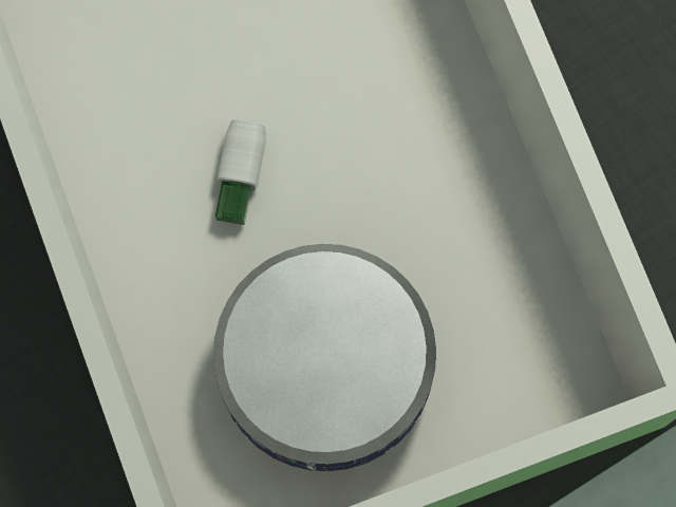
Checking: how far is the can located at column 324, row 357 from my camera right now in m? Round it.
Around 0.7m.
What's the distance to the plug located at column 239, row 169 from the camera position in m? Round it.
Estimated at 0.74m.
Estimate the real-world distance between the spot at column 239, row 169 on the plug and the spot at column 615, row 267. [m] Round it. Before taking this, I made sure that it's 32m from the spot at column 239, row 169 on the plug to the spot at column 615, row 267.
About 0.16m, going by the photo. Is 32m a typo?
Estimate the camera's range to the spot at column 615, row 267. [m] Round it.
The camera is 0.67m from the spot at column 615, row 267.
